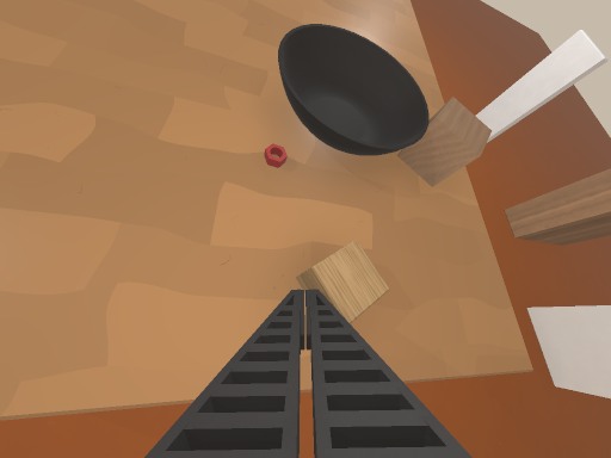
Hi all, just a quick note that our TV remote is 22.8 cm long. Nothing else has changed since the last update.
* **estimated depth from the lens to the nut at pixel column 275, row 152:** 18.1 cm
